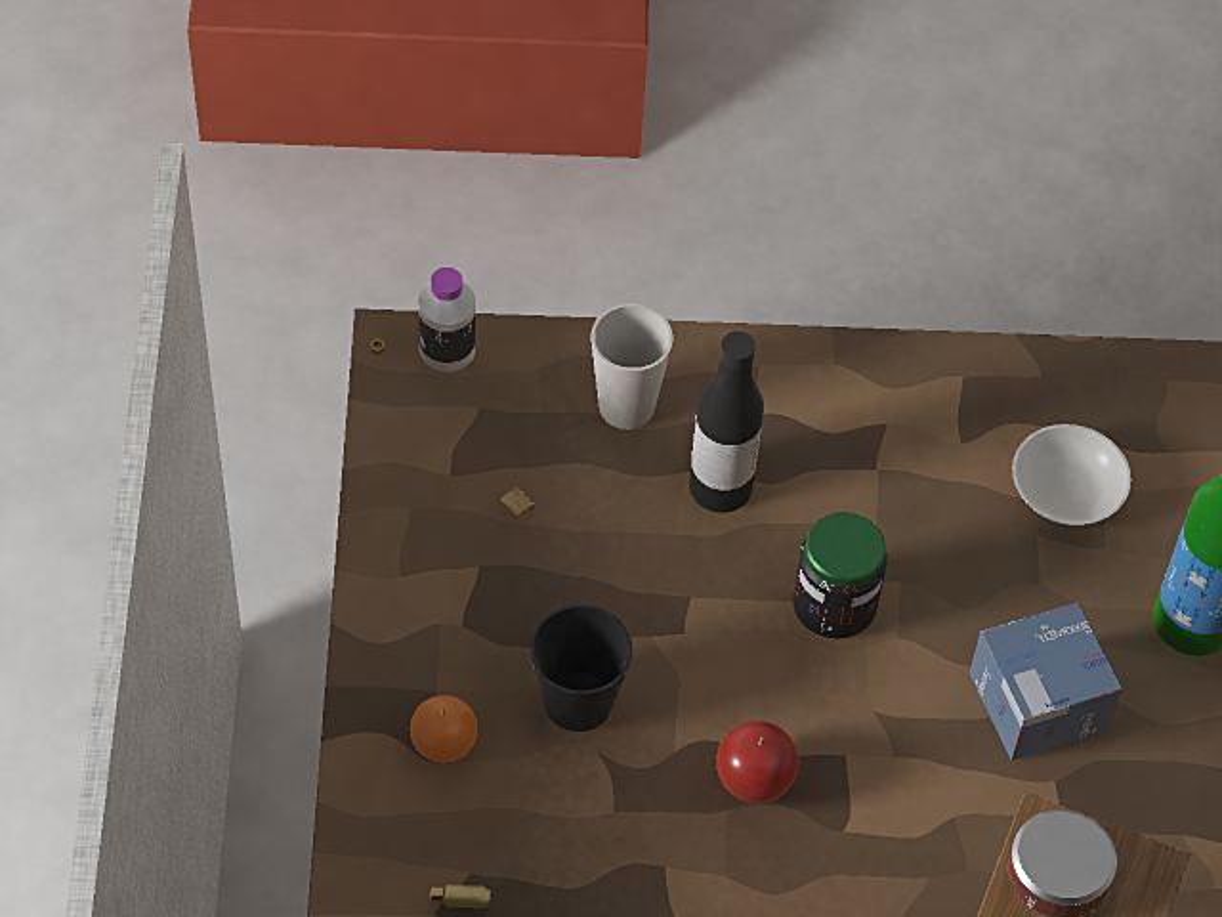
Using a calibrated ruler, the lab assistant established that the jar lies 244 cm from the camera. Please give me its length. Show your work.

Depth: about 244.0 cm (your figure)
Edges: (830, 637), (850, 513)
Apparent size = sqrt((850 - 830)^2 + (637 - 513)^2) = 126 px
Focal length: about 3180 px
Real size = depth * apparent size / focal length = 244.0 * 126 / 3180 = 9.7 cm
